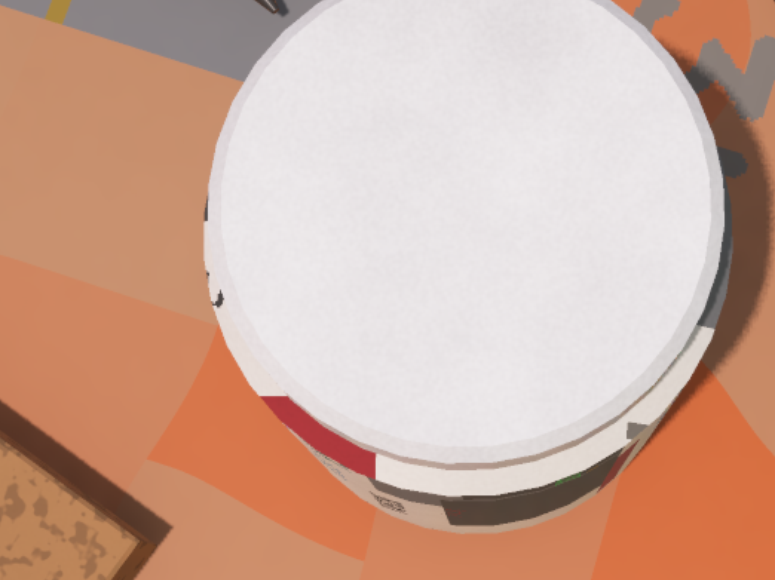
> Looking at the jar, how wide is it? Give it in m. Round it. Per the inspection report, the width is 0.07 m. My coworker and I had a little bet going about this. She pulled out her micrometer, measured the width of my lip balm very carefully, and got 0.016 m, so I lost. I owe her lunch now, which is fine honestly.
0.07 m
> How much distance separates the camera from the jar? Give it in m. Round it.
Approximately 0.27 m
